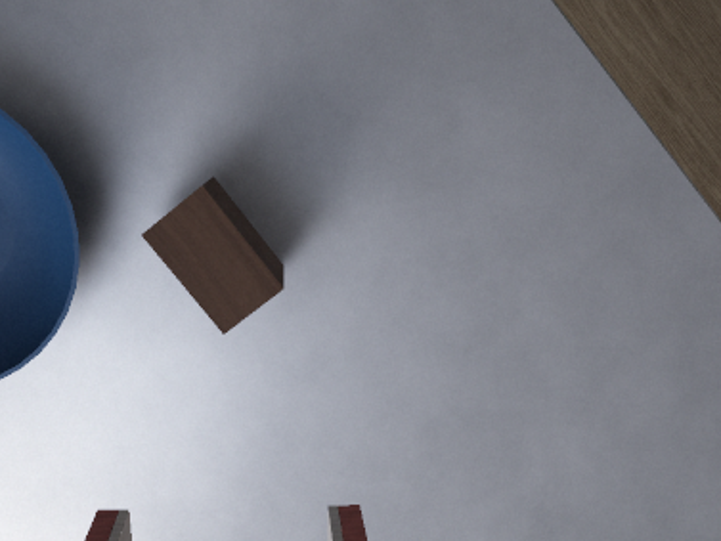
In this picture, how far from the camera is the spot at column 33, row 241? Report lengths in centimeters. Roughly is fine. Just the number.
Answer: 46
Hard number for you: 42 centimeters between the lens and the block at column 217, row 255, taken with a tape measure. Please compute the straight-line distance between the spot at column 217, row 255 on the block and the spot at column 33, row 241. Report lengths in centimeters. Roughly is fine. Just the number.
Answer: 14
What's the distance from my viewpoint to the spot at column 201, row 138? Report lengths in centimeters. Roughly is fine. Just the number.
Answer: 48
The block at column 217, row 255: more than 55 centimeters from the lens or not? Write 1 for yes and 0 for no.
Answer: 0
